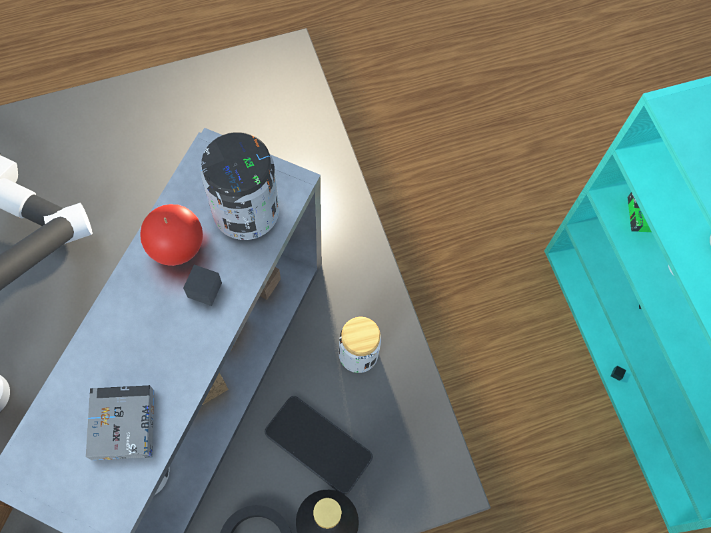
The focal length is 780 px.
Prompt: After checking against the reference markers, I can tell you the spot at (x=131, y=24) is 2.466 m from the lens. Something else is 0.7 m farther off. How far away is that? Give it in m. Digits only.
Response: 3.166

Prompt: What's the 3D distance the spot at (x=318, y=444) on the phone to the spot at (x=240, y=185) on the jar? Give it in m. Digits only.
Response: 0.468

